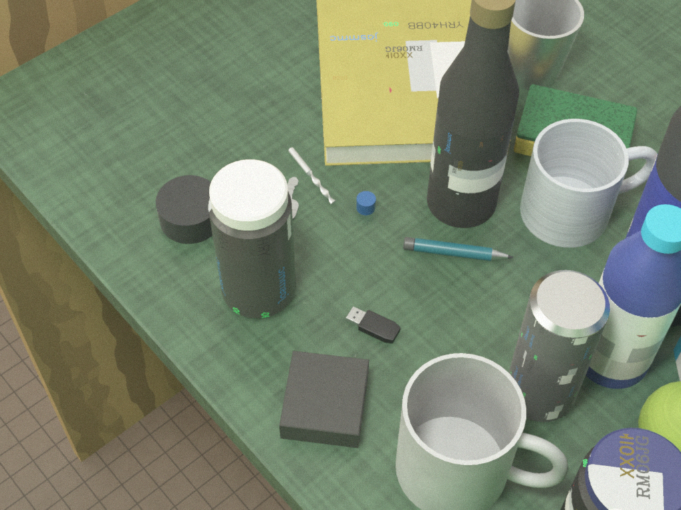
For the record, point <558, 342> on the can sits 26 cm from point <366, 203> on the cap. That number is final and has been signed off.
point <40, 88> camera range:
103.6 cm
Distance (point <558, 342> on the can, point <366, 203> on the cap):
26 cm
